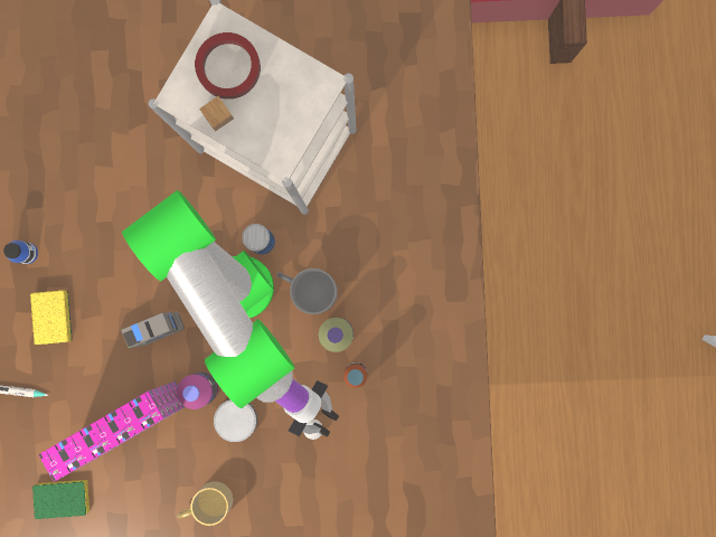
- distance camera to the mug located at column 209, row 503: 7.4 feet
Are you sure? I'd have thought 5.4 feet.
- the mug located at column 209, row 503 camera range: 7.4 feet
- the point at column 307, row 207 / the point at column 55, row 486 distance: 2.4 feet
